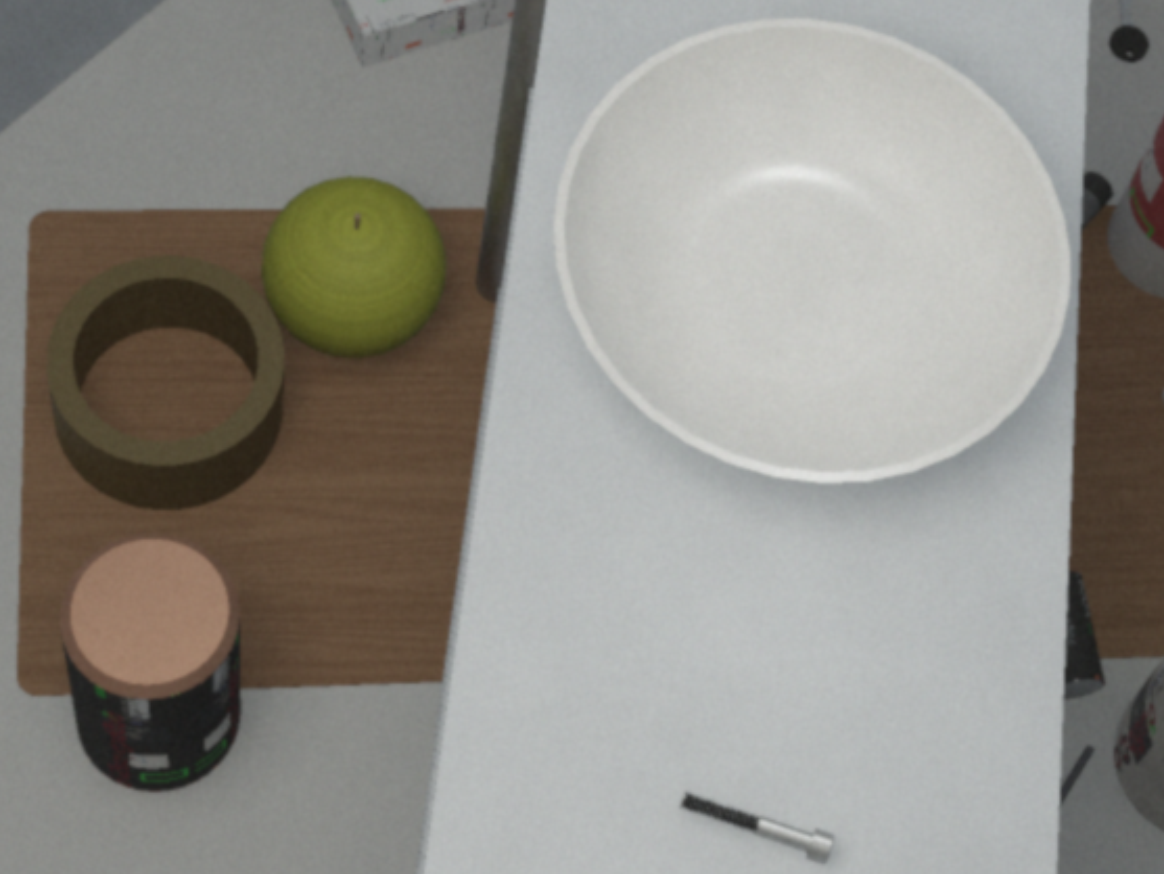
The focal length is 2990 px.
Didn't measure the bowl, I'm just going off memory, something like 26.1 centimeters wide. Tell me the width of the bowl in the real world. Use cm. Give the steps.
Depth ≈ 92.6 cm
Opposite edges: (579, 134), (1044, 366)
Span in the image = √((1044 - 579)² + (366 - 134)²) = 520 px
True span = depth × span in the image / focal length = 92.6 × 520 / 2990 = 16.1 cm
